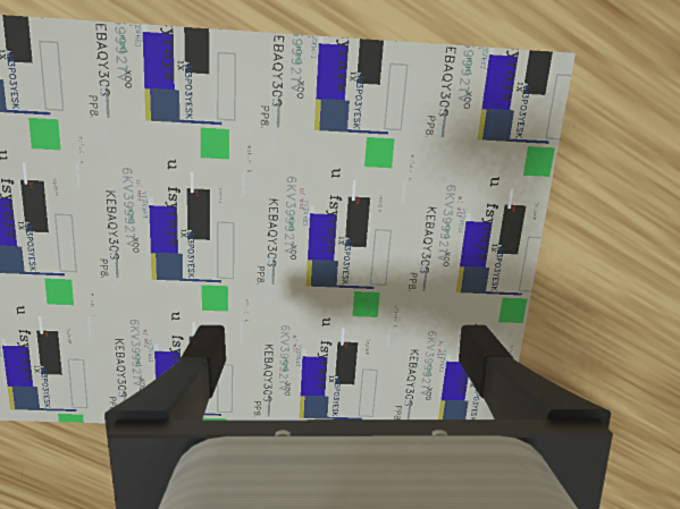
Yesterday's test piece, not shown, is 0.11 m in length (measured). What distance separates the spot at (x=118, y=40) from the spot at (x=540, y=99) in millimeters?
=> Roughly 200 millimetres
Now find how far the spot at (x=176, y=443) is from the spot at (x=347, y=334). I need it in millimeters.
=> Roughly 156 millimetres
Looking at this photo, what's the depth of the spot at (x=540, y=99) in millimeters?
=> Roughly 220 millimetres
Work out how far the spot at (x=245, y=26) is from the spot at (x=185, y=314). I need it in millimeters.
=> Roughly 146 millimetres
